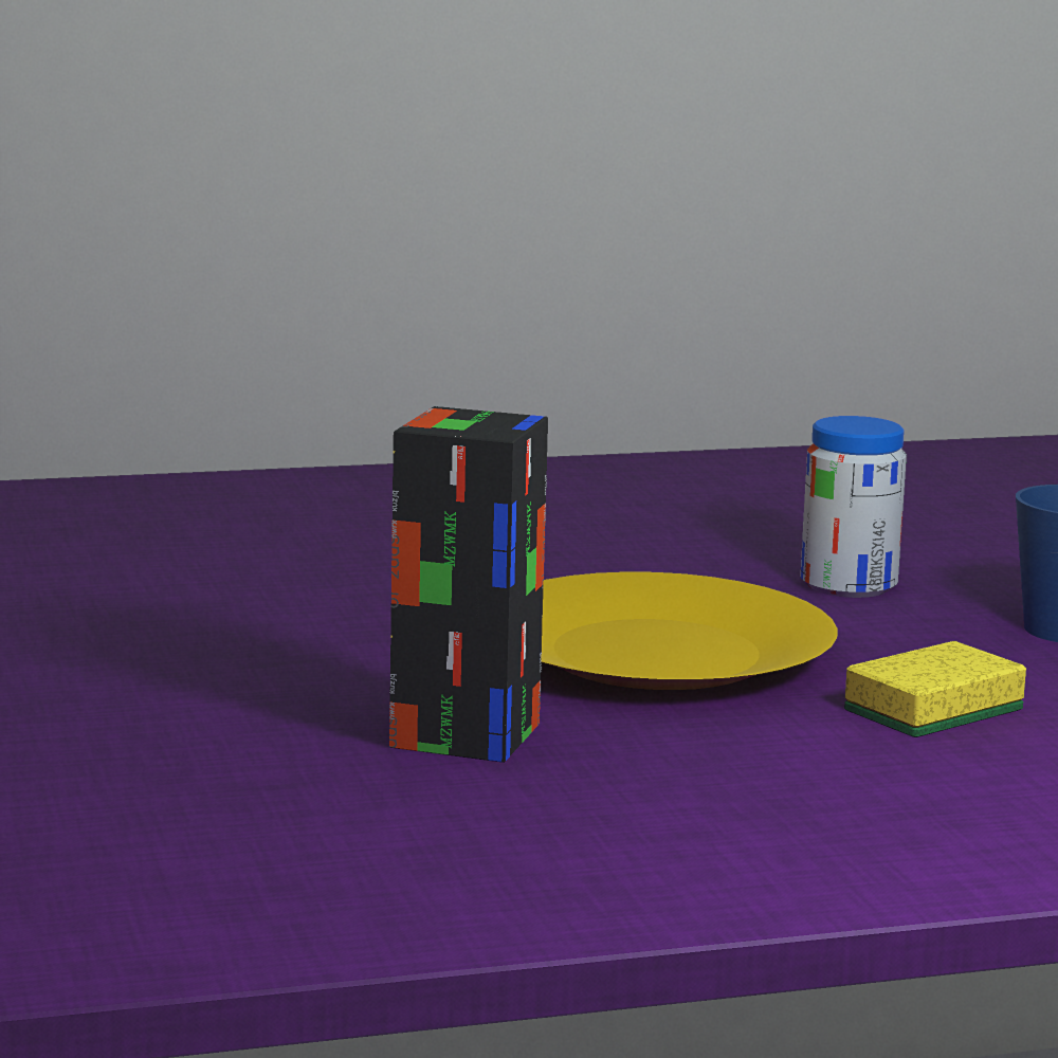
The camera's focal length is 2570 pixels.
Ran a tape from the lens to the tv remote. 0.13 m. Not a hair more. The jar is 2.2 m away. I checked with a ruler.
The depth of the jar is 2.2 m.
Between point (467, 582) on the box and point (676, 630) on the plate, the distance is 0.36 m.
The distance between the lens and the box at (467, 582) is 1.79 m.
